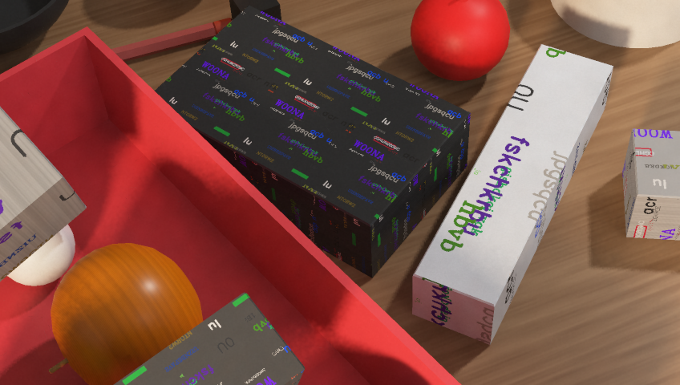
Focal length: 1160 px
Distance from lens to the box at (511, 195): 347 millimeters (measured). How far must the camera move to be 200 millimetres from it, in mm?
147
